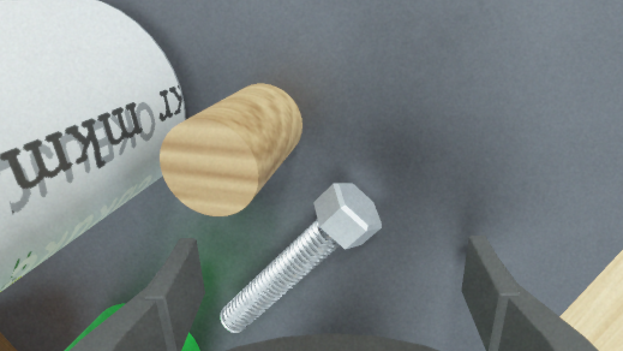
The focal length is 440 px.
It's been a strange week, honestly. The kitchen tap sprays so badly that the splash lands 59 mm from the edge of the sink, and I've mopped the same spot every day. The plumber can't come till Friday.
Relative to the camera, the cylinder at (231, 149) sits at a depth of 105 mm.
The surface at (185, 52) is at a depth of 144 mm.
